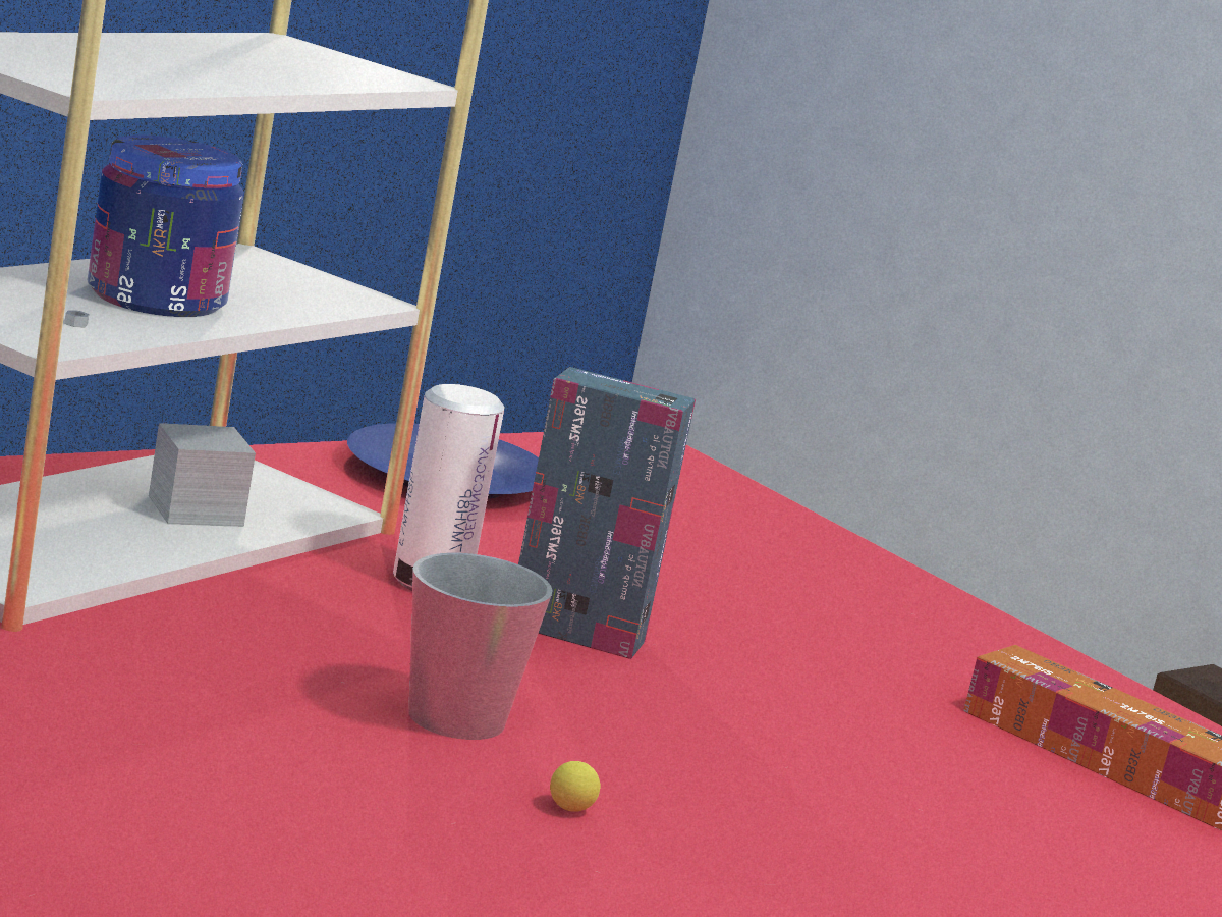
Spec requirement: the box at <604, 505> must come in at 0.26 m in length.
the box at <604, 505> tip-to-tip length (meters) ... 0.17
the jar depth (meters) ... 1.55
